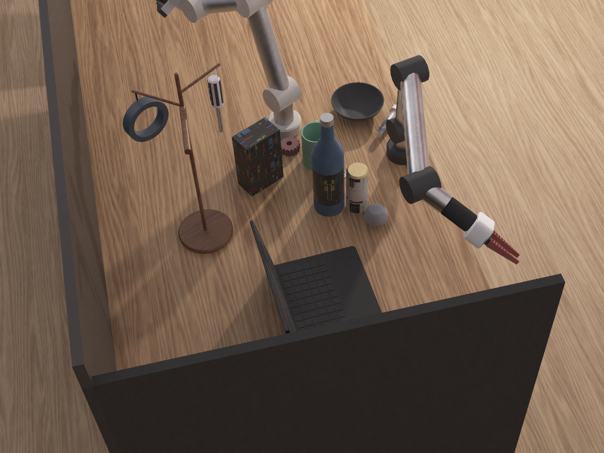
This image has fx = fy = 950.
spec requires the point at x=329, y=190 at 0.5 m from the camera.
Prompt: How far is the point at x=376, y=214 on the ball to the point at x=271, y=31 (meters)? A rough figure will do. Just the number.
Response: 0.5

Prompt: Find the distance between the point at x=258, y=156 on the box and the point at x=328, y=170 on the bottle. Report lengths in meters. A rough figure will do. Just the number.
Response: 0.2

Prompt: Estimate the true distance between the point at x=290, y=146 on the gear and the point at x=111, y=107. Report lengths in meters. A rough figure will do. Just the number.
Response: 0.5

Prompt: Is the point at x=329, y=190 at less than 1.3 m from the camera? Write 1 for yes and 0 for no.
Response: 0

